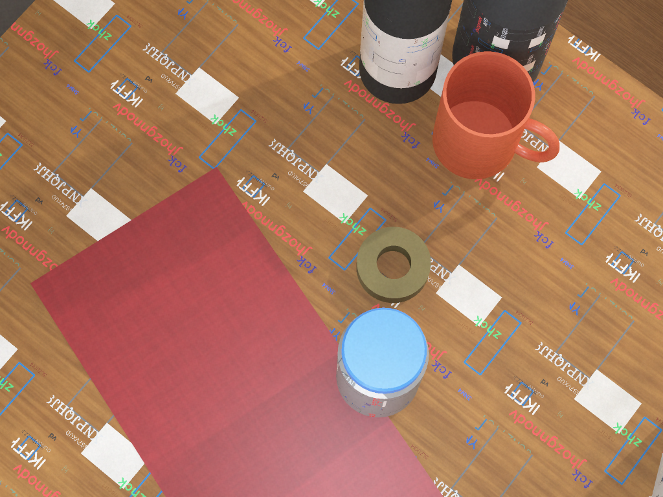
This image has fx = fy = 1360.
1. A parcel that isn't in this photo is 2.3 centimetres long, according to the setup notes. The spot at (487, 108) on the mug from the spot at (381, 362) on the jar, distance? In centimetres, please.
31.9
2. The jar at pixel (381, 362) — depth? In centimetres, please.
111.6
